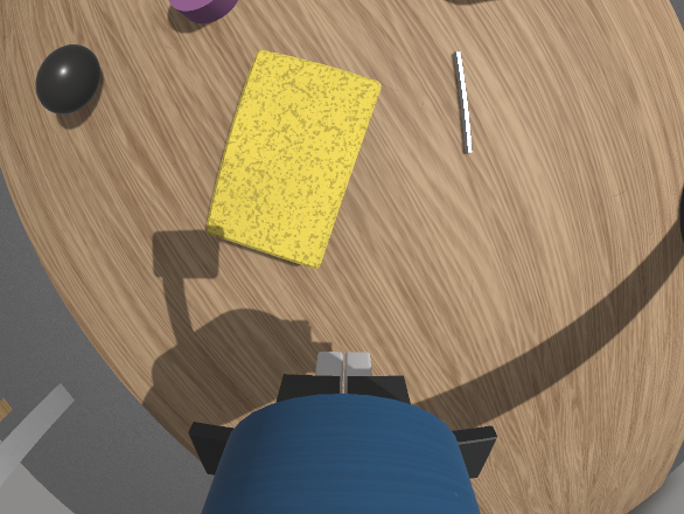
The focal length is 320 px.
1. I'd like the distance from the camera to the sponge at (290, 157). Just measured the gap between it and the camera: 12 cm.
12 cm.
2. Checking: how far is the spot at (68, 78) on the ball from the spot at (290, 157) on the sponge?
13 cm.
